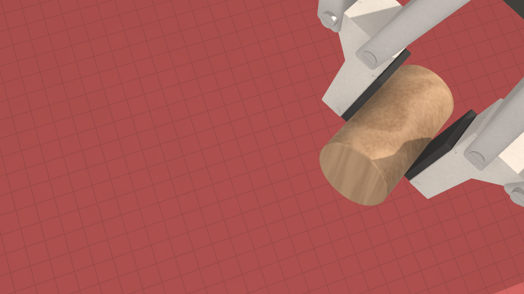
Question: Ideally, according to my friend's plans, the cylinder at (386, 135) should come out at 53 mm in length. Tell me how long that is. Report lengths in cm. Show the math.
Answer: Depth: about 21.1 cm
Endpoints: (337, 191), (441, 78)
Apparent size = sqrt((441 - 337)^2 + (191 - 78)^2) = 154 px
Focal length: about 680 px
Actual size = depth * apparent size / focal length = 21.1 * 154 / 680 = 4.8 cm
